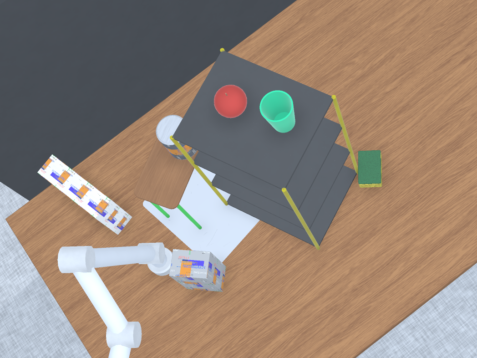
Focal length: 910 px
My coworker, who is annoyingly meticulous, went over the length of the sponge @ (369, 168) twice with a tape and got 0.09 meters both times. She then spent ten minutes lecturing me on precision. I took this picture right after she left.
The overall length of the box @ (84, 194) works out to 0.25 meters.
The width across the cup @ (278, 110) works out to 0.08 meters.
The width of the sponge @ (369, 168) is 0.06 meters.
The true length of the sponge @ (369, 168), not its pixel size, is 0.09 meters.
